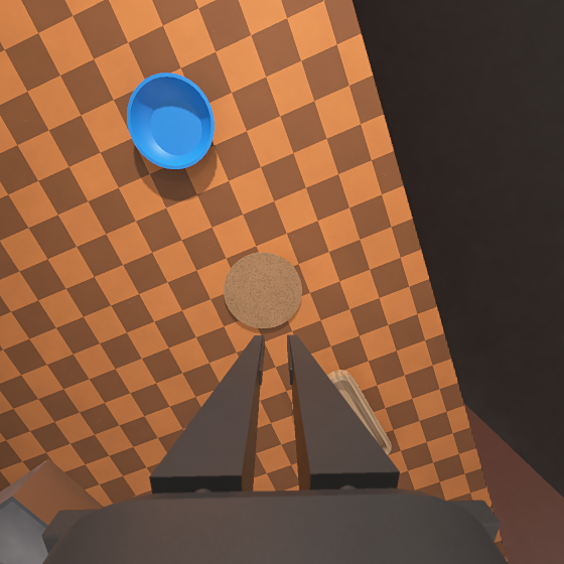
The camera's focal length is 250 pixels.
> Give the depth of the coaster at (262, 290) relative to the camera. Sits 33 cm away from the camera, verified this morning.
33 cm
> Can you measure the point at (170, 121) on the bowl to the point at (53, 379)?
38.3 cm
